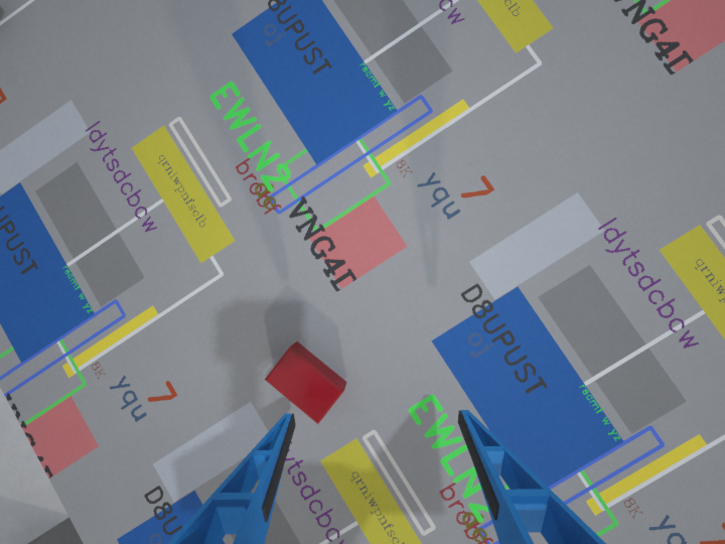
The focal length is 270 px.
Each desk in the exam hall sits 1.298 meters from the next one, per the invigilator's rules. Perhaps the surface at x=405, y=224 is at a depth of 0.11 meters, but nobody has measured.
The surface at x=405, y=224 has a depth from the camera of 0.137 meters.
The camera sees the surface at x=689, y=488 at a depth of 0.125 meters.
